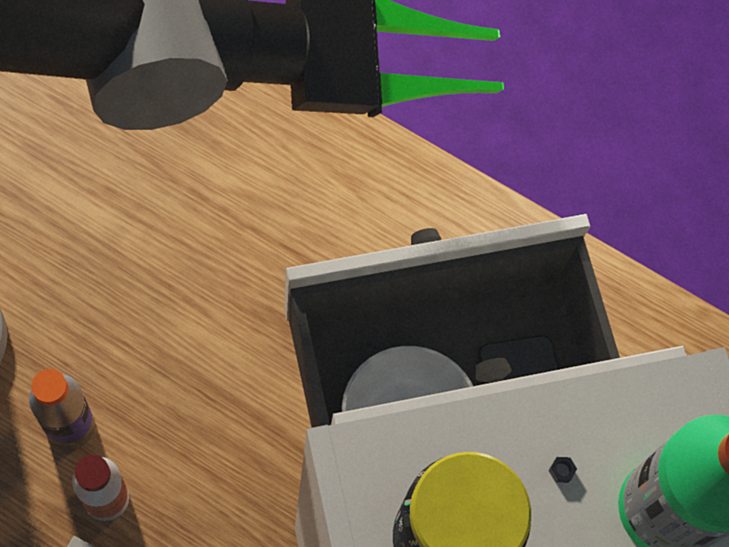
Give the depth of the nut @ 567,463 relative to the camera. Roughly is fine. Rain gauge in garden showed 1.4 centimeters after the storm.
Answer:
91 centimeters
